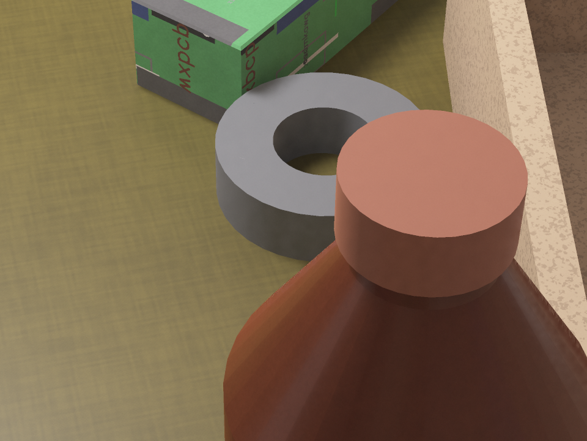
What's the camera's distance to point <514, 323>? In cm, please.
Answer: 25.9
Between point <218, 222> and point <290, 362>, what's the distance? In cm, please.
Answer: 22.3
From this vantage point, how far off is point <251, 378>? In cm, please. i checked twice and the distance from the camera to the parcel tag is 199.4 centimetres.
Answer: 27.5
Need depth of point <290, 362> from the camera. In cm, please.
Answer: 26.6
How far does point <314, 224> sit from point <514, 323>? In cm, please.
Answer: 20.7
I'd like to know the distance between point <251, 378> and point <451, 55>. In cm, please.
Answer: 27.4
